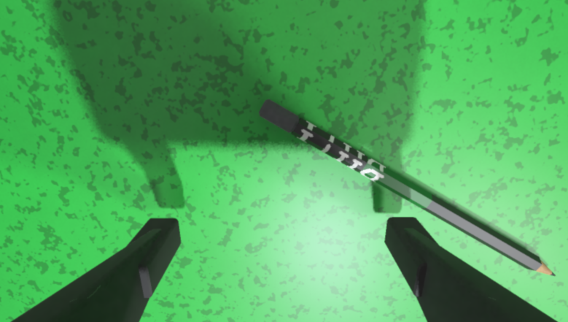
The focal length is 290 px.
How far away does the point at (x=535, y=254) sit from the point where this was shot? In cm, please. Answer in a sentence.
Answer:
In camera coordinates, the point at (x=535, y=254) has a depth of 12.6 centimetres.
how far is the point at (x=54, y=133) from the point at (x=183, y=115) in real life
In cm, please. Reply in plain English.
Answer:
Straight-line distance, the point at (x=183, y=115) to the point at (x=54, y=133): 5.2 centimetres.
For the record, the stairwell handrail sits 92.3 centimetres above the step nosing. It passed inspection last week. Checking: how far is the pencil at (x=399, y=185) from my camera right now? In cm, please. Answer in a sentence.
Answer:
In camera coordinates, the pencil at (x=399, y=185) has a depth of 11.1 centimetres.
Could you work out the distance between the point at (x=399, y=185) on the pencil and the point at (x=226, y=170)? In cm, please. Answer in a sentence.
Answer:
A string stretched from the point at (x=399, y=185) on the pencil to the point at (x=226, y=170) would measure 6.8 centimetres.
